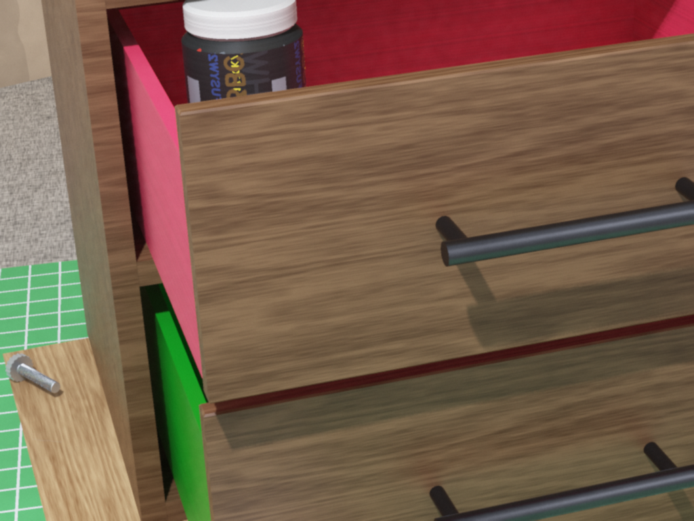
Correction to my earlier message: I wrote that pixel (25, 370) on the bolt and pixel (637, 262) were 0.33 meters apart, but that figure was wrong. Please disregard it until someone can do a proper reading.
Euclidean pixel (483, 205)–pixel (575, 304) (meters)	0.07
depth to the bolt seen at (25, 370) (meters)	1.05
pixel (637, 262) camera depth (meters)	0.71
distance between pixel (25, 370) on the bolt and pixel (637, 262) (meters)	0.5
